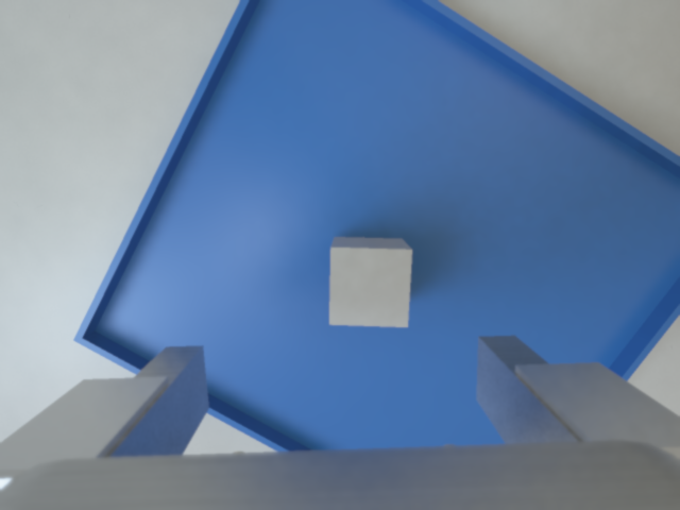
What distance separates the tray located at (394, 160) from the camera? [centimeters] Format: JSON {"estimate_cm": 19.7}
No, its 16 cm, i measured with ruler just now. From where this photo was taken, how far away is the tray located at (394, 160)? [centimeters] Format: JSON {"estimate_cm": 16}
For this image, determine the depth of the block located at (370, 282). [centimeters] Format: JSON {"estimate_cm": 14}
